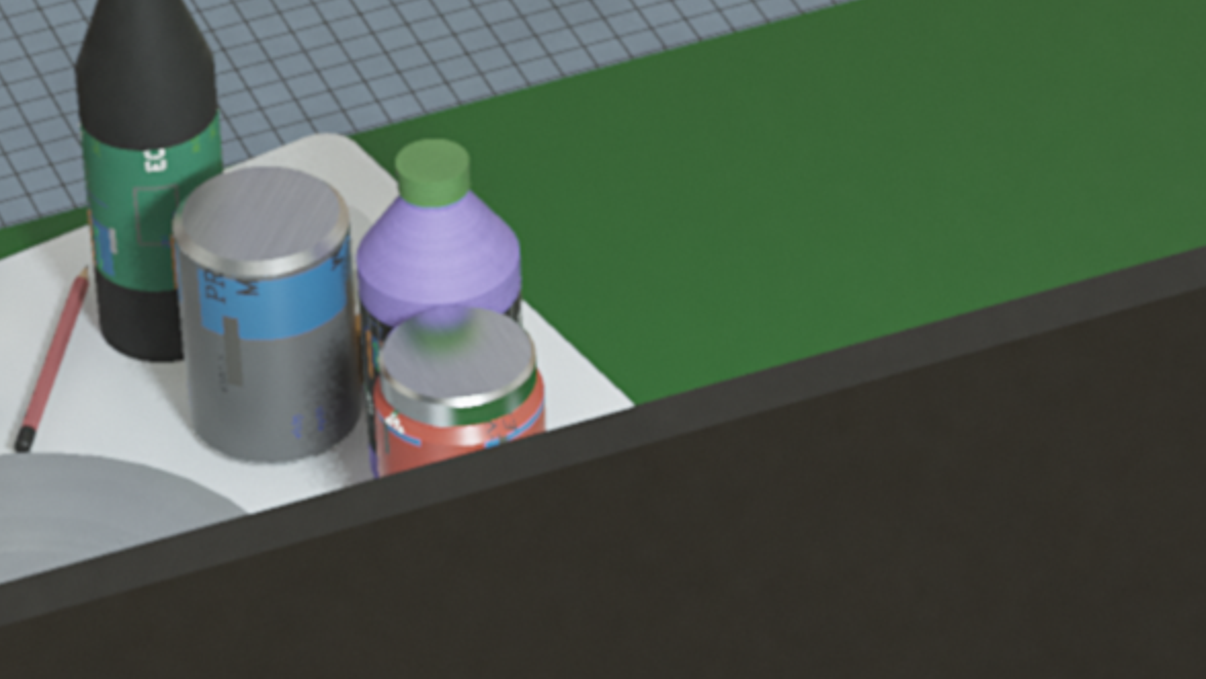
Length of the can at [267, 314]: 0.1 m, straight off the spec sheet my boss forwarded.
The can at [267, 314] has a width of 0.06 m.
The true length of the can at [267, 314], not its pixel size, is 0.1 m.
